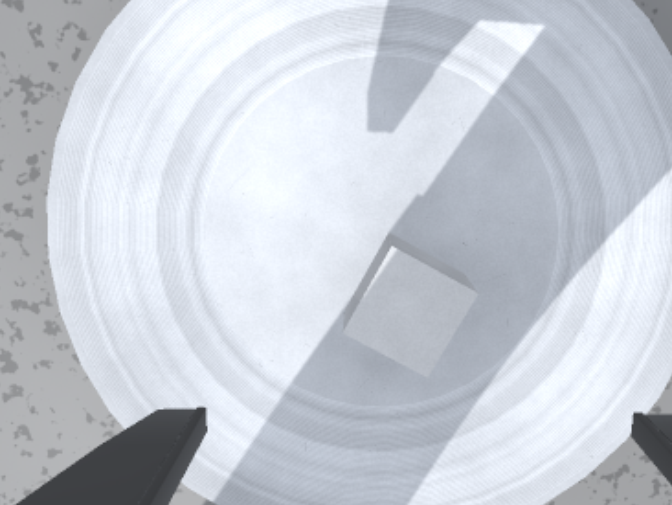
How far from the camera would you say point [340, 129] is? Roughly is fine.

9 inches.

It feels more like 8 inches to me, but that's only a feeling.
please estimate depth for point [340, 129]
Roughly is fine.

9 inches.

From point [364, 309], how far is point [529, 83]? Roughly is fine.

4 inches.

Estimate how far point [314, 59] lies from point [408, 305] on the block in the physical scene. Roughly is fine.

3 inches.

